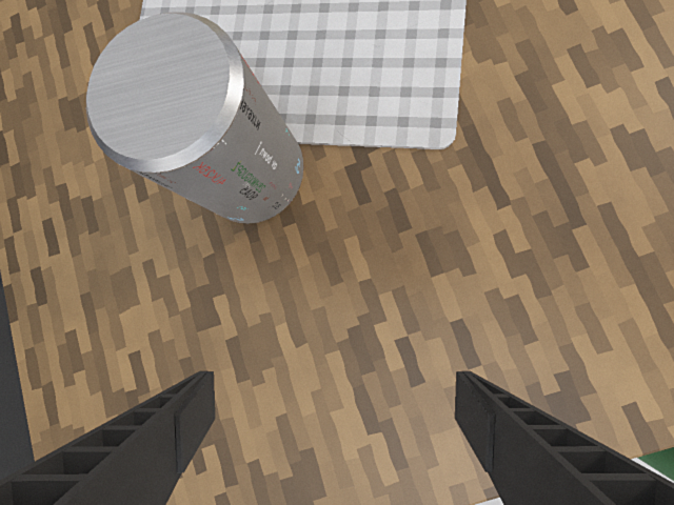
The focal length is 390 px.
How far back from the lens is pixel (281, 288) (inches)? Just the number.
10
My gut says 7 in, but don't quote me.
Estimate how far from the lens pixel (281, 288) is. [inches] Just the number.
10
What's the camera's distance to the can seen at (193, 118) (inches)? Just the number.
6
